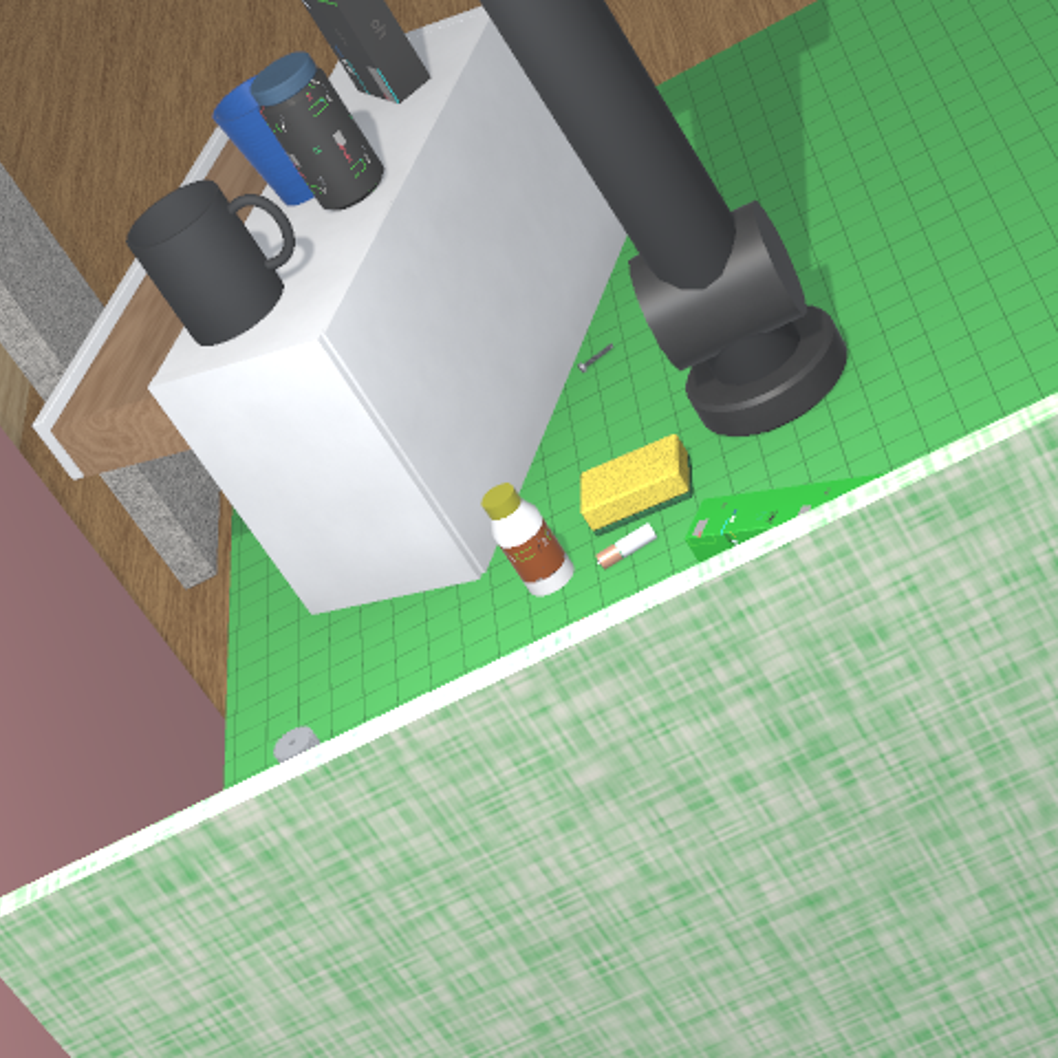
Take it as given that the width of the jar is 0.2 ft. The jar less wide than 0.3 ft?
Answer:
Yes.
